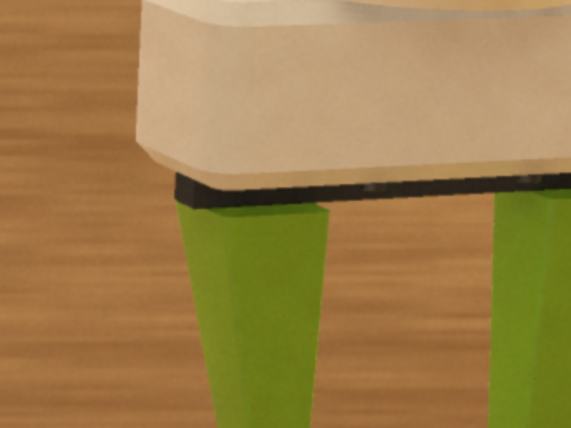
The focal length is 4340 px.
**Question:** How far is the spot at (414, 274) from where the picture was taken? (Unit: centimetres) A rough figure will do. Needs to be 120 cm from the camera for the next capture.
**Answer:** Somewhere near 102 cm.

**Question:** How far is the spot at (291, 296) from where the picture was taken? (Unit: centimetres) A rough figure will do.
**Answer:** It's about 82 cm away.

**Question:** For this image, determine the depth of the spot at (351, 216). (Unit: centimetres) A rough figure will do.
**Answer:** Looks like 102 cm.

